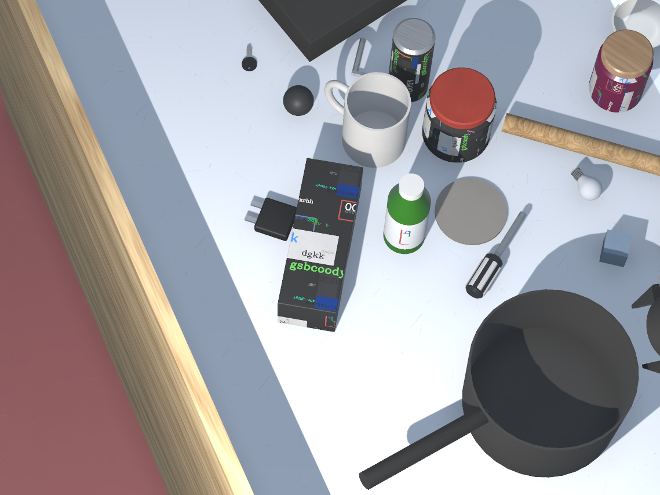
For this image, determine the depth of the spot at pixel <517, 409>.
Estimated at 2.38m.
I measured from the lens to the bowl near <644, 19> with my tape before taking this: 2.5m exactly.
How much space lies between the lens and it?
2.5m from the camera.
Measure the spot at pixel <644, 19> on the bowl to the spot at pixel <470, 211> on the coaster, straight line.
Straight line: 0.36m.
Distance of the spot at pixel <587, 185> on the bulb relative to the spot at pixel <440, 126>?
I get 0.2m.
